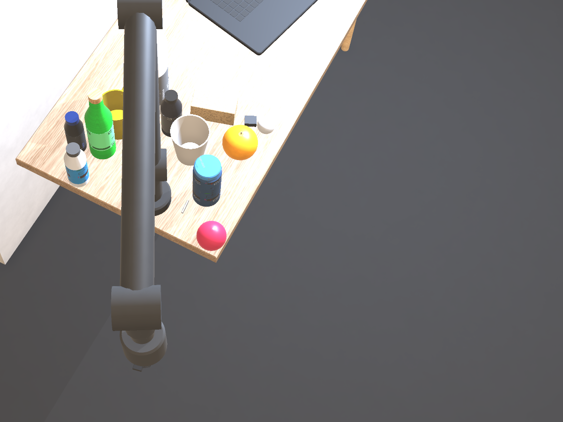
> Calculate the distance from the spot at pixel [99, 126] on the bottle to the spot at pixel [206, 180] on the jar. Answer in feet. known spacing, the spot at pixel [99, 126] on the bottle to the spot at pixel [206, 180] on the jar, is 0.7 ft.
0.7
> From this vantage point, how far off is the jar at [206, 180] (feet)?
5.5
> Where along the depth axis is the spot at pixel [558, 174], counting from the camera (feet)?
8.7
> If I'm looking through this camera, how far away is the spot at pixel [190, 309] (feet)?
7.8
